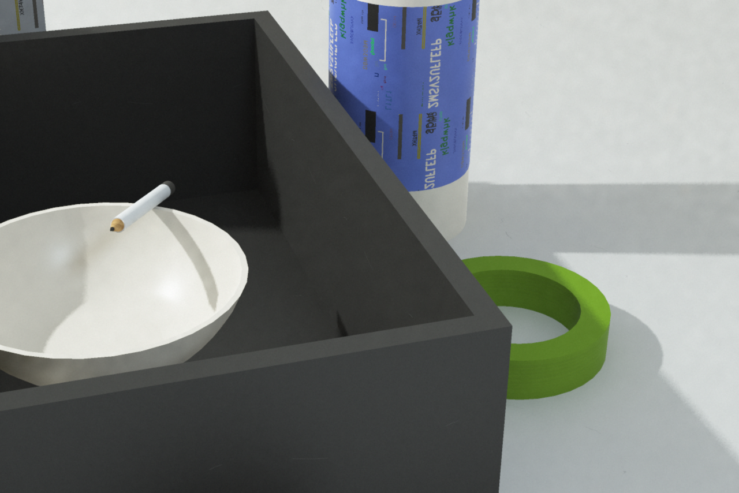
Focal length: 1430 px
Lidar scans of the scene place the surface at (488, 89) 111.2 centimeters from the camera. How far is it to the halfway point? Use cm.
Going by the figure you gave, it's 55.6 centimeters.
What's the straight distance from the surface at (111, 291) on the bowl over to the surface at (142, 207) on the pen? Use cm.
5.1 centimeters
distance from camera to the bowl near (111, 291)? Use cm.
73.5 centimeters from the camera.
